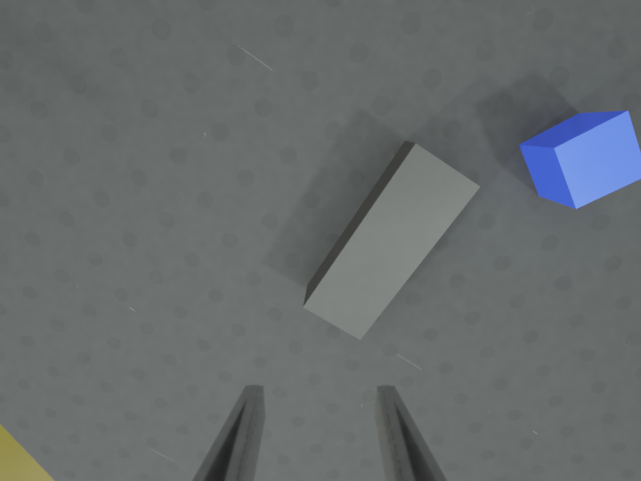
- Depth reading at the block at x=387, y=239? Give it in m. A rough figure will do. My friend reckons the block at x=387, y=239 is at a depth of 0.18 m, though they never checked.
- The distance between the lens and the block at x=387, y=239 is 0.19 m.
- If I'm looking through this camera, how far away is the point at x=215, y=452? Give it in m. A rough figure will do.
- The z-distance from the camera to the point at x=215, y=452 is 0.07 m.
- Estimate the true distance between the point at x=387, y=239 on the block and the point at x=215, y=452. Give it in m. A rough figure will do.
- Between the point at x=387, y=239 on the block and the point at x=215, y=452, the distance is 0.14 m.
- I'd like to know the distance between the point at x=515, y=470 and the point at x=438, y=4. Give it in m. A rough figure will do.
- The vector from the point at x=515, y=470 to the point at x=438, y=4 has a length of 0.34 m.
